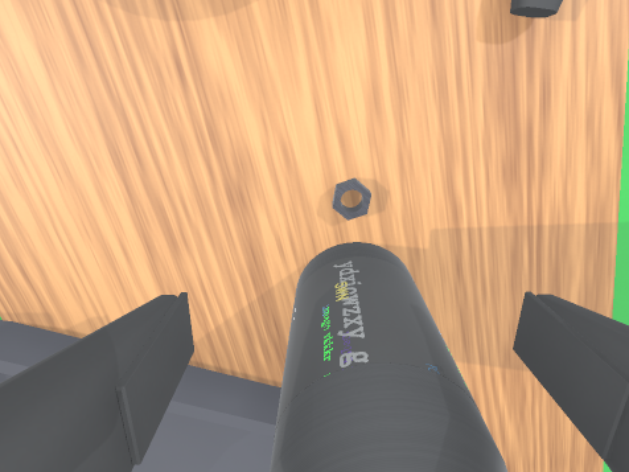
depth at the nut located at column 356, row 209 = 139 millimeters
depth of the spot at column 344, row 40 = 125 millimeters
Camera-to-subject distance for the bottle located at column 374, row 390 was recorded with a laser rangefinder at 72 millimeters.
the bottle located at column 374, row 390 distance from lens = 72 millimeters
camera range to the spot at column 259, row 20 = 124 millimeters
